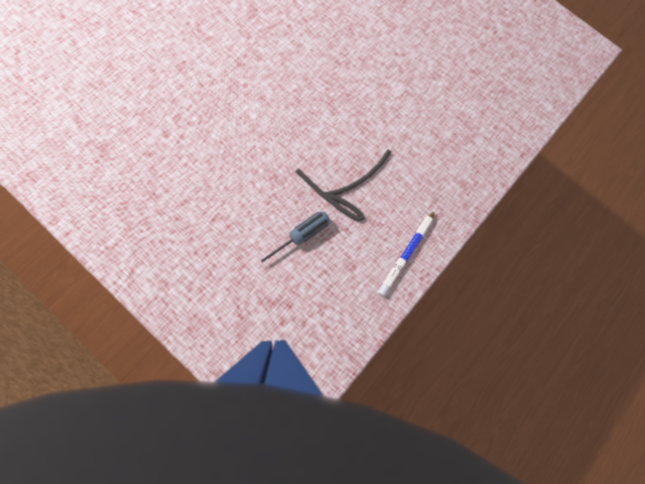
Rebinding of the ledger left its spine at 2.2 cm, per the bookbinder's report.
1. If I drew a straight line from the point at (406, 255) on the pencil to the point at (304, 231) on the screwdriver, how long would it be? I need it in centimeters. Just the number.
11.9
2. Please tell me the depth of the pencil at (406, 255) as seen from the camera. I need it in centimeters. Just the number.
42.4
